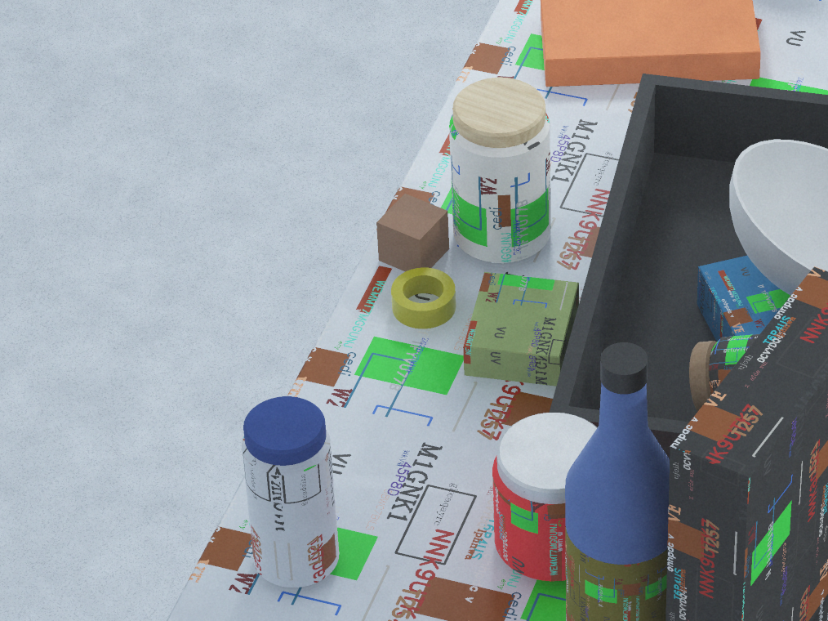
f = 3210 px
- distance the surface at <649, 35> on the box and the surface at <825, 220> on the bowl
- 30 centimeters
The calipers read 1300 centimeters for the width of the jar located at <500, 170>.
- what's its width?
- That 1300 centimeters doesn't fit this picture. I'd estimate 8 centimeters.
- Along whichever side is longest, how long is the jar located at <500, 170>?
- 15 centimeters
